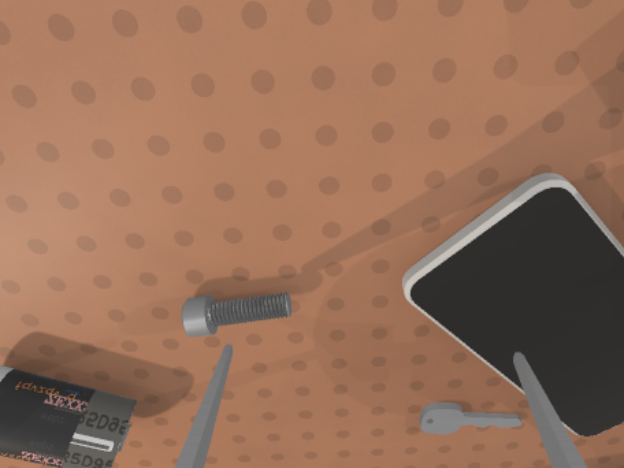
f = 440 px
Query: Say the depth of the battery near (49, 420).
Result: About 186 mm
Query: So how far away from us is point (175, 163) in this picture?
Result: About 149 mm
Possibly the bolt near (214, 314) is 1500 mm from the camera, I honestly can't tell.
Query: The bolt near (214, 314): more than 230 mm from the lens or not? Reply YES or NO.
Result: NO
